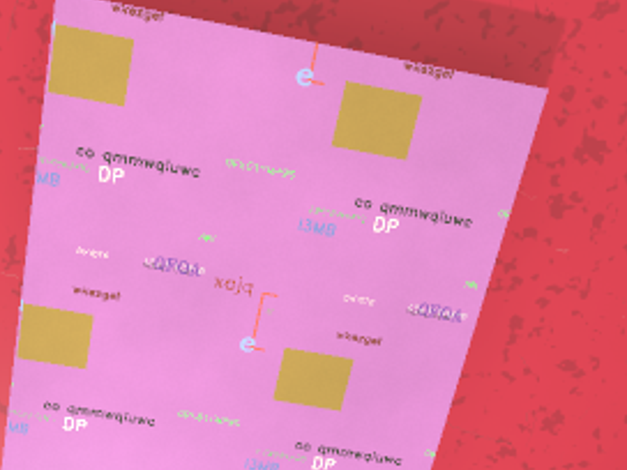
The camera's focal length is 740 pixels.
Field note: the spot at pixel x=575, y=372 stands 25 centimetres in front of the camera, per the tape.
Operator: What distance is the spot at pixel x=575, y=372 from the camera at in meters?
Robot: 0.25 m
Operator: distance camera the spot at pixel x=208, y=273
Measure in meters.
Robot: about 0.213 m
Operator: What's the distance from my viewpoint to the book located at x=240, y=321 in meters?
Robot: about 0.218 m
